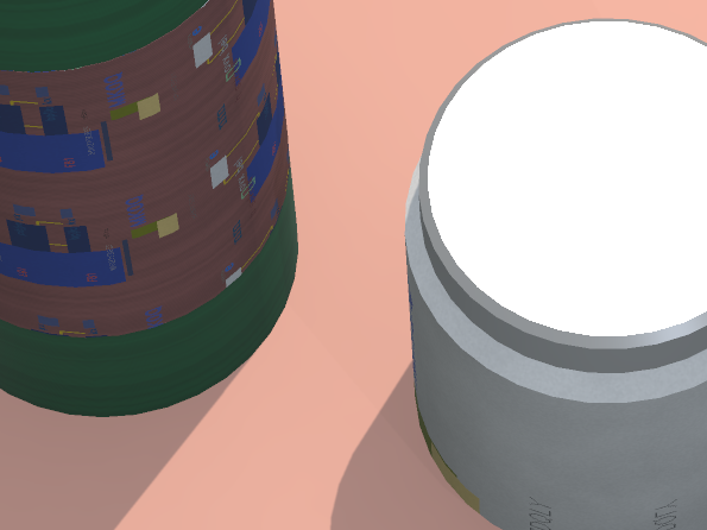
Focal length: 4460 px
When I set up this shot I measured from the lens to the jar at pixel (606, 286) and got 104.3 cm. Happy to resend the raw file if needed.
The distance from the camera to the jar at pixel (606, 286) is 104.3 cm.
